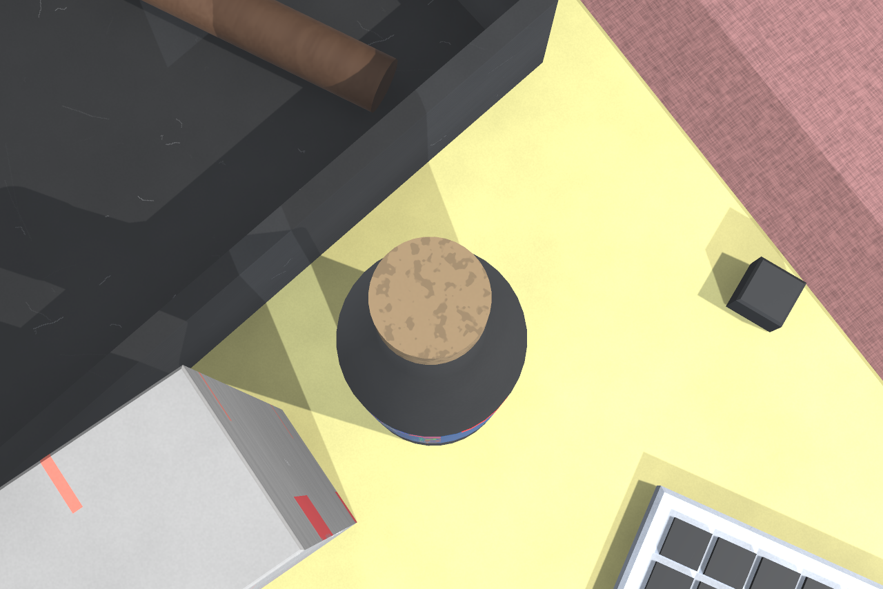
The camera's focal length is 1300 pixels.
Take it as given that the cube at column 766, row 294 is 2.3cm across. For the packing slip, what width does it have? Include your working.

Real span ≈ 2.3 cm, as given
So the width is 2.3 cm.
